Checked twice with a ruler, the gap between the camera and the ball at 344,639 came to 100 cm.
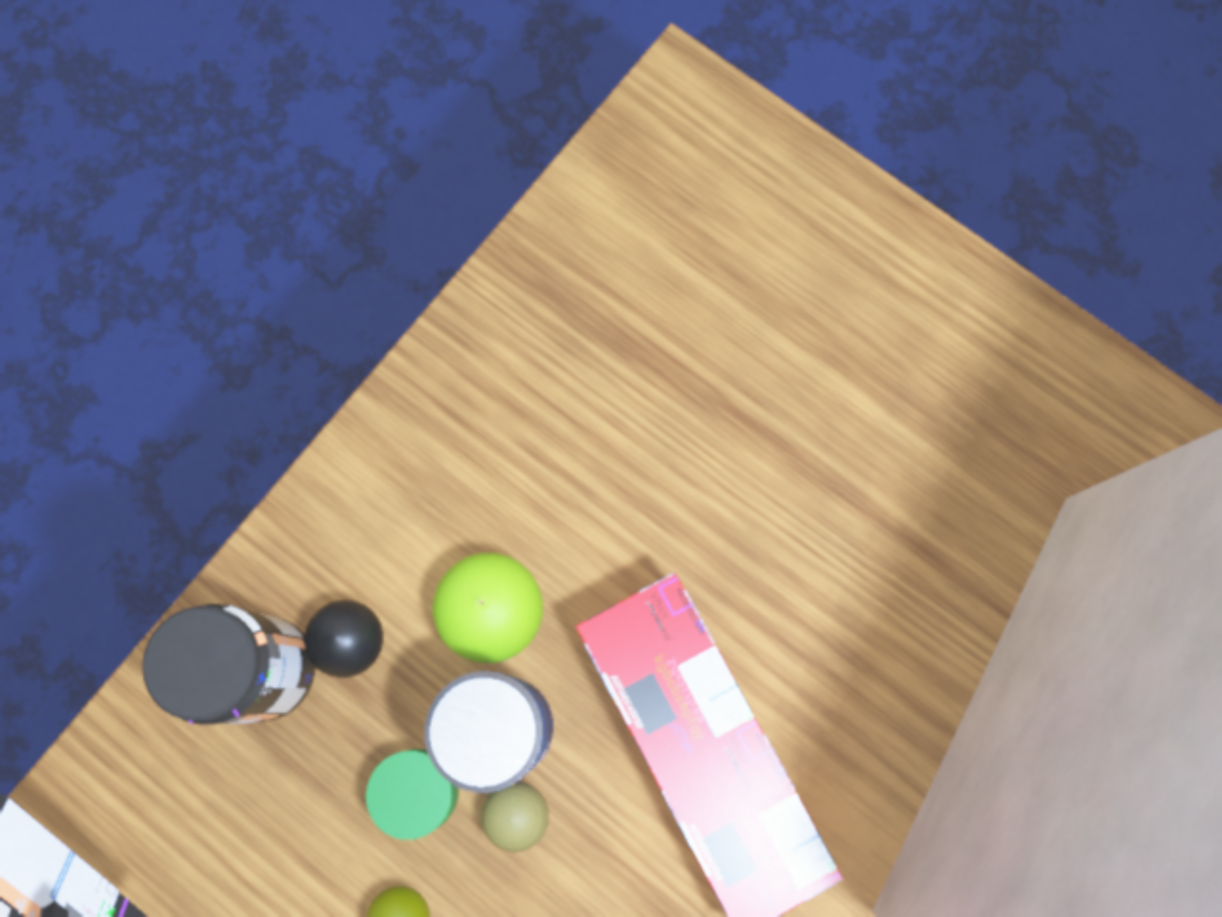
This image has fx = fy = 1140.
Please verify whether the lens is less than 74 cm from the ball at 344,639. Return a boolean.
False
